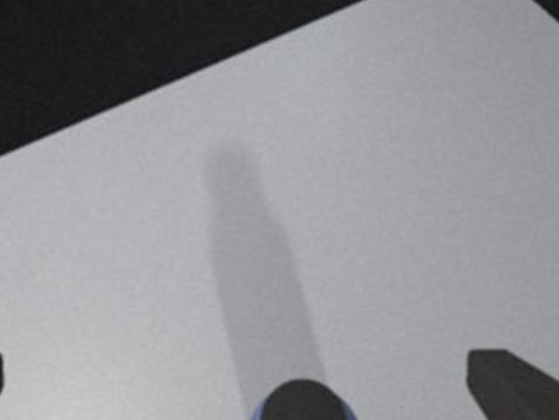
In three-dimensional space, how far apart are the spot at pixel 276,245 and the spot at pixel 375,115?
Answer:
Approx. 12.2 centimeters.
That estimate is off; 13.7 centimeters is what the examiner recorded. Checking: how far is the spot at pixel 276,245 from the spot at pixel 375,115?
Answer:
13.7 centimeters.
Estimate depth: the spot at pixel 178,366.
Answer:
Approx. 41.1 centimeters.
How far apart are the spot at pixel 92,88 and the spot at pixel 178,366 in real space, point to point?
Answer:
Approx. 124.9 centimeters.
